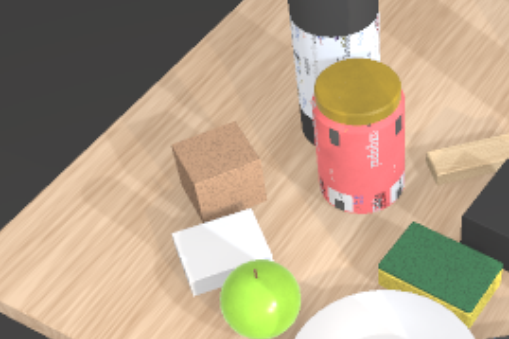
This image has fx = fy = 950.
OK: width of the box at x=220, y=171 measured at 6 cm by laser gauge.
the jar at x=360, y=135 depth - 65 cm.
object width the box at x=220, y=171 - 6 cm.
